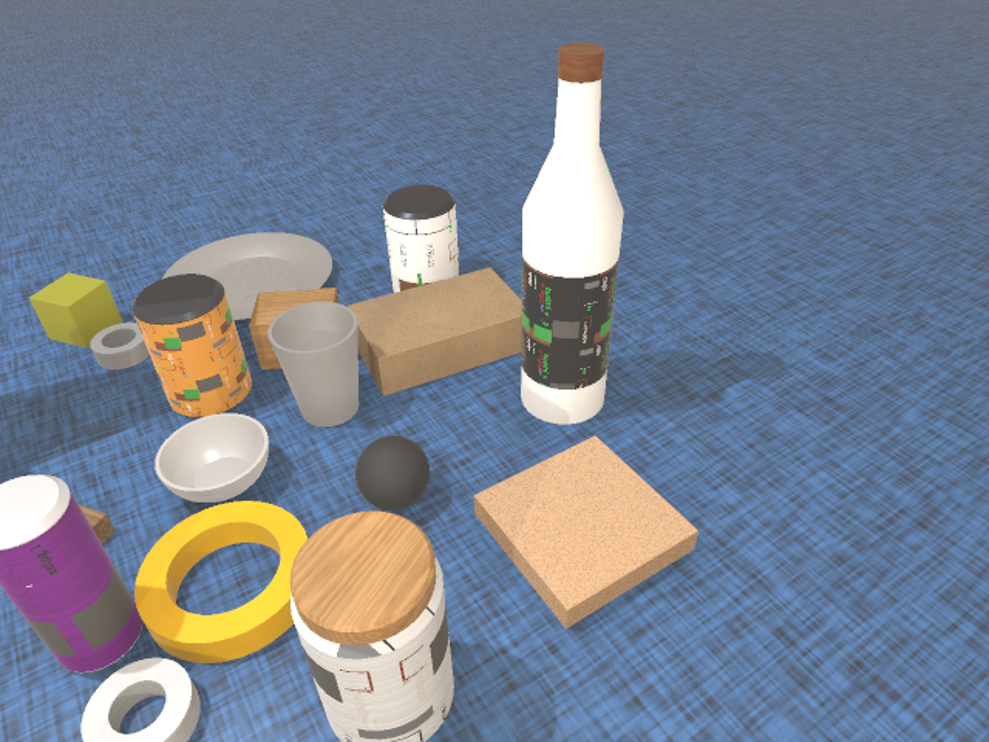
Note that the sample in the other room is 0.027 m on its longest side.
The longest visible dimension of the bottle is 0.302 m.
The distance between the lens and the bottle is 0.525 m.
